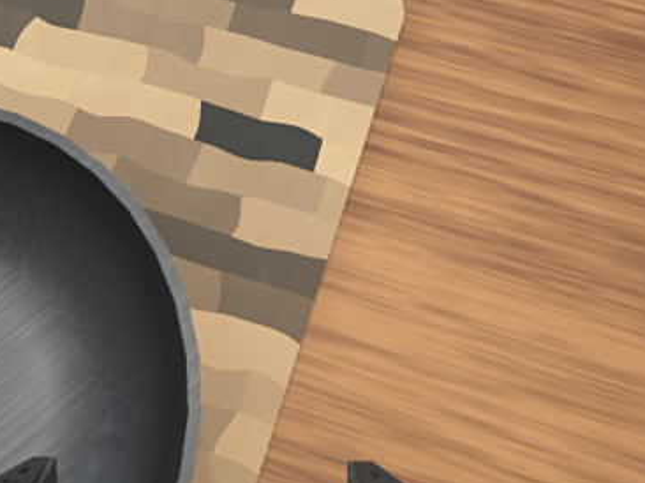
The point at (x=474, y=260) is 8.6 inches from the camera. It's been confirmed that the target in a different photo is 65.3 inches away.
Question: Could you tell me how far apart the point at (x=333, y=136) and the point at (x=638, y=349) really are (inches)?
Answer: 3.9 inches

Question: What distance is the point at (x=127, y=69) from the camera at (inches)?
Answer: 8.9 inches

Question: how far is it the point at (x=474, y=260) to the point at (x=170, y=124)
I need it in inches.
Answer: 3.8 inches

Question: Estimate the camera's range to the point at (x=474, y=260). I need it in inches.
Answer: 8.6 inches

